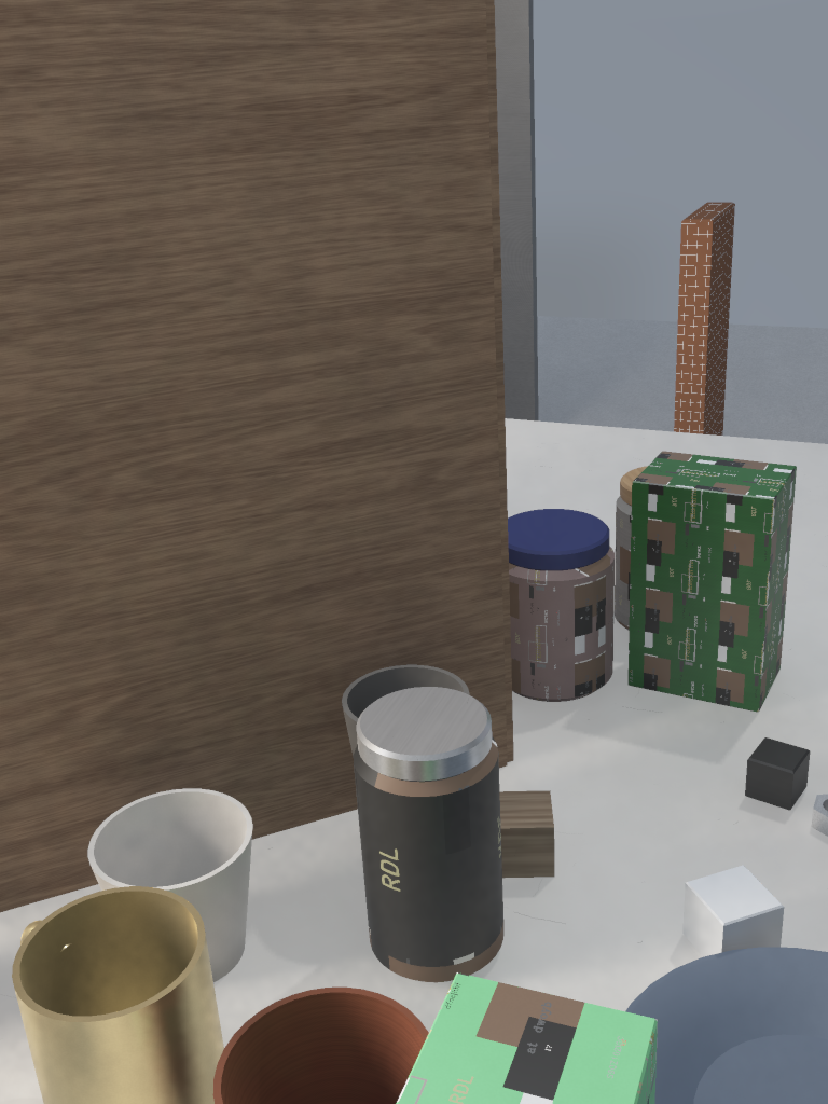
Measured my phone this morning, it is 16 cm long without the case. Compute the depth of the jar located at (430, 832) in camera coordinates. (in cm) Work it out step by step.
Actual size: about 15.0 cm
Opposite edges: (423, 687), (433, 981)
Size in pixels = sqrt((433 - 423)^2 + (981 - 687)^2) = 294 px
Focal length: about 1180 px
Distance from the camera = focal length * actual size / size in pixels = 1180 * 15.0 / 294 = 60.2 cm
